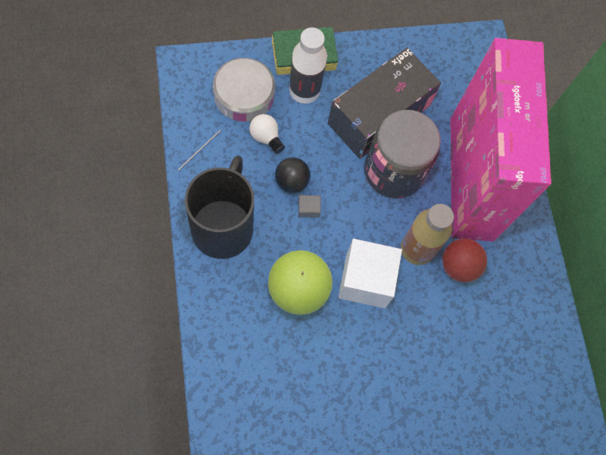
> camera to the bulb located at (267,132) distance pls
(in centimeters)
102.2
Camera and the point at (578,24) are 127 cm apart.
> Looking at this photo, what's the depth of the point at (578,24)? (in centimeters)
127
